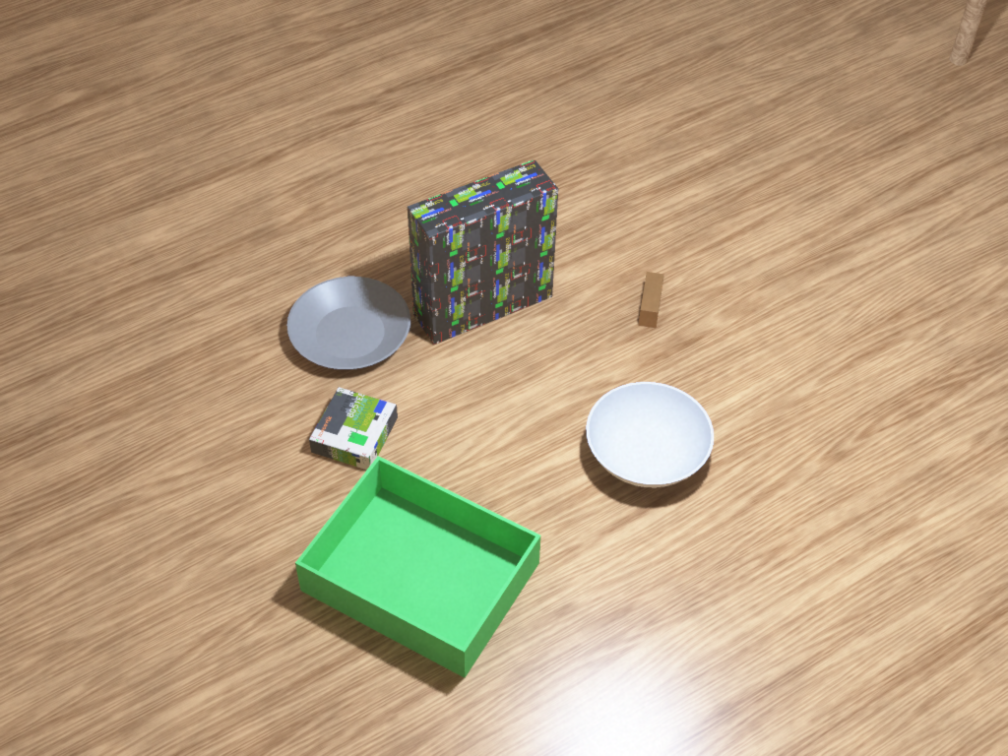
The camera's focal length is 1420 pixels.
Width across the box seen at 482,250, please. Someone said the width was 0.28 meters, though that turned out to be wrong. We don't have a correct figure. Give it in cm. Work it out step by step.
Depth ≈ 176.8 cm
Opposite edges: (411, 278), (555, 225)
Span in the image = √((555 − 411)² + (278 − 225)²) = 153 px
Physical span = depth × span in the image ÷ focal length = 176.8 × 153 ÷ 1420 = 19.0 cm
